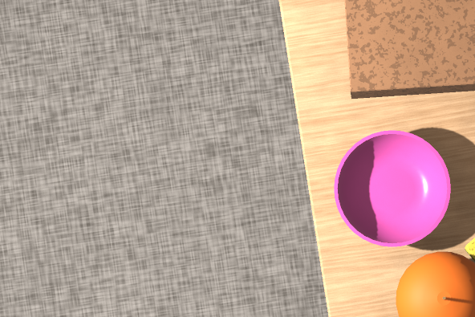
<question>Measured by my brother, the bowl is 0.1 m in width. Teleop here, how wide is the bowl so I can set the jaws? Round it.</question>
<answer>The bowl measures 0.1 m across.</answer>
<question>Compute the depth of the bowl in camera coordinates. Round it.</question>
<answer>The camera is separated from the bowl by 2.5 m.</answer>
